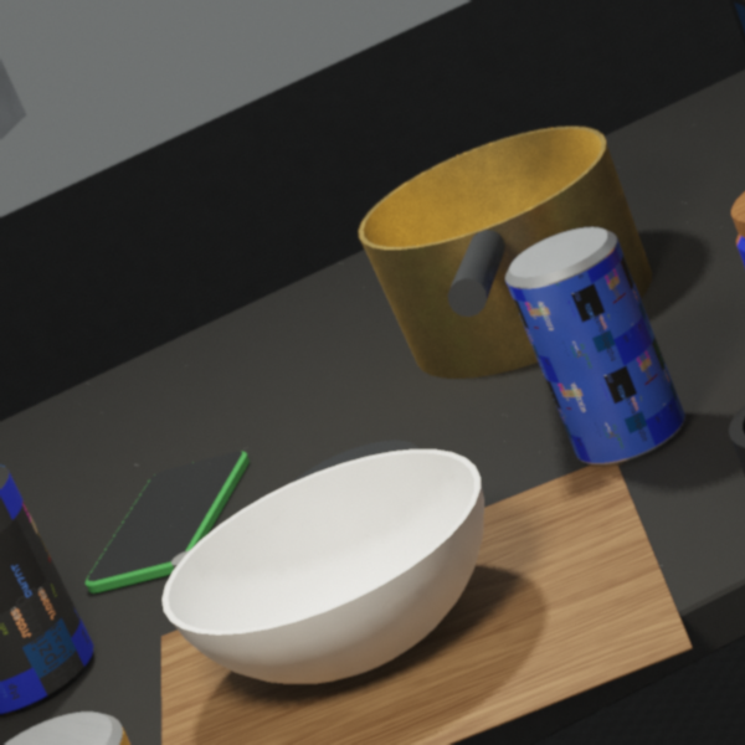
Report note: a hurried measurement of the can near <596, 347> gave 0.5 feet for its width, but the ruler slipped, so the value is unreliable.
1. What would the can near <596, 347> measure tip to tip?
0.4 feet
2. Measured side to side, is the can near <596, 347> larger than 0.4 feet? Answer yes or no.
no
